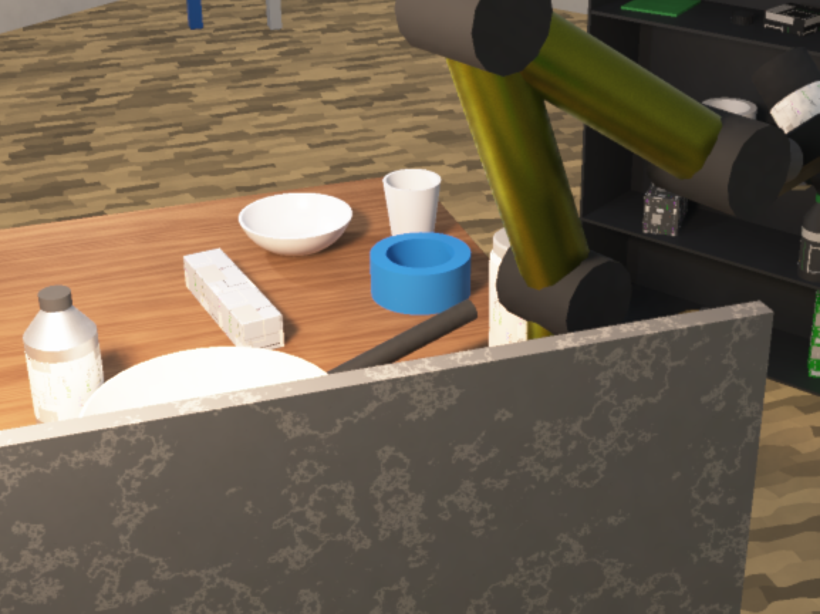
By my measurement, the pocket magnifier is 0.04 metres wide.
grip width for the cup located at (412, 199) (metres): 0.06
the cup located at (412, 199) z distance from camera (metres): 1.62
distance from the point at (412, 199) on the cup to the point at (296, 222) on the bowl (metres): 0.17
